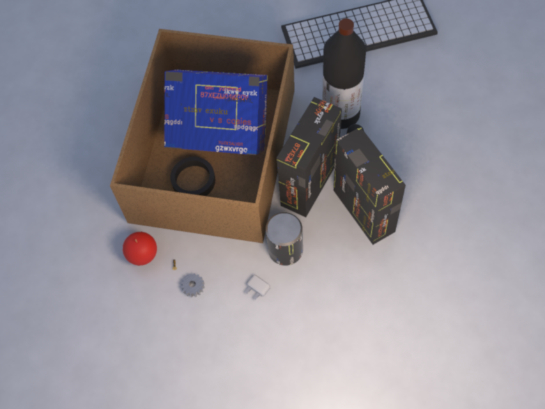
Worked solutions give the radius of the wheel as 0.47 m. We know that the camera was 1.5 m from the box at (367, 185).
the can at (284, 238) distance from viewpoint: 1.56 m
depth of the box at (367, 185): 1.5 m
